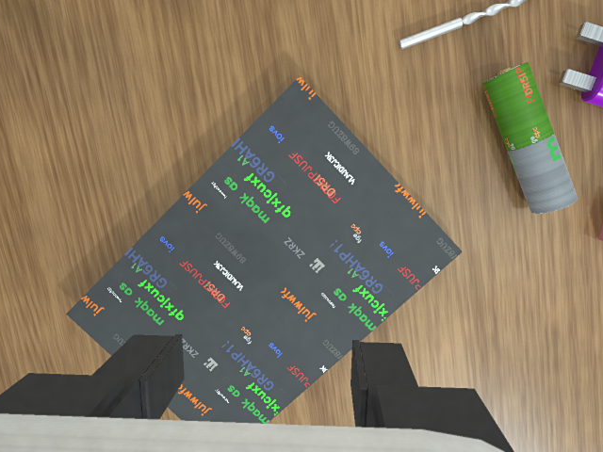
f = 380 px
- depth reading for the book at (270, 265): 19.9 centimetres
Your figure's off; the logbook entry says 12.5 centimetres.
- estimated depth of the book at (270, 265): 12.5 centimetres
